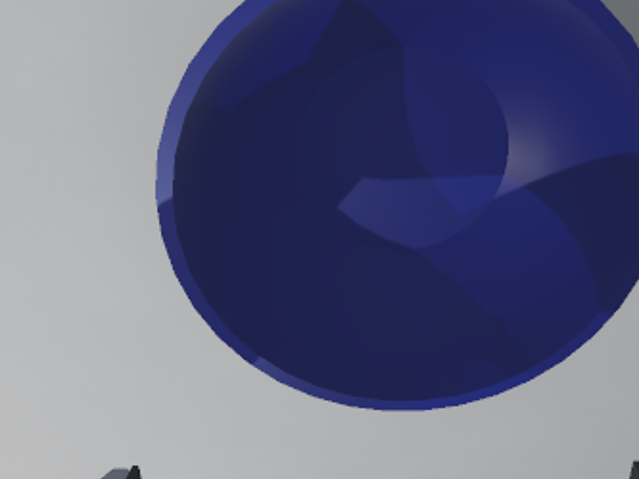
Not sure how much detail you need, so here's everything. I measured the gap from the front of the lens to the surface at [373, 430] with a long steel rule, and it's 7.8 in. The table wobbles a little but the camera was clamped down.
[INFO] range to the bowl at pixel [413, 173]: 6.1 in
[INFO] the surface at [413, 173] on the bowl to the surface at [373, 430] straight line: 3.5 in
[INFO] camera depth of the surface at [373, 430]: 7.8 in
